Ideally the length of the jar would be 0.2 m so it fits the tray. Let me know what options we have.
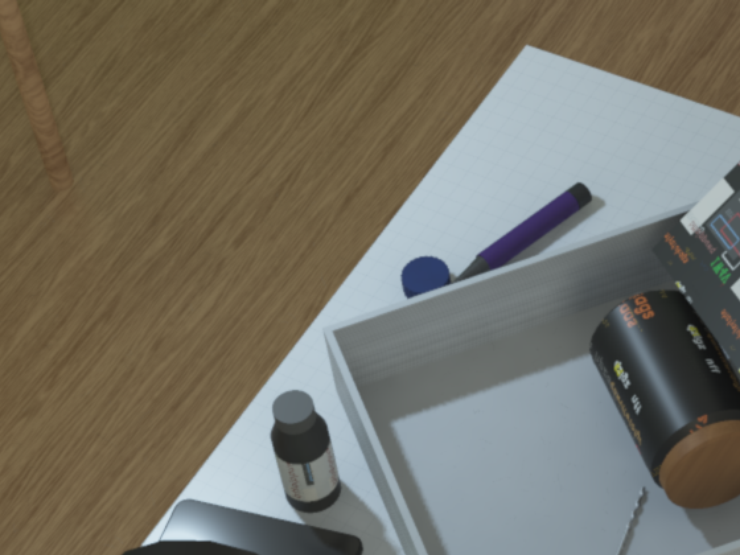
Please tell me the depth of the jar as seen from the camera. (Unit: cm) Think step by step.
Physical span ≈ 16.2 cm
Edge pixels: (630, 297), (732, 499)
Span in pixels = √((732 − 630)² + (499 − 297)²) = 226 px
Focal length ≈ 2600 px
Depth = focal length × physical span / span in pixels = 2600 × 16.2 / 226 = 186.4 cm
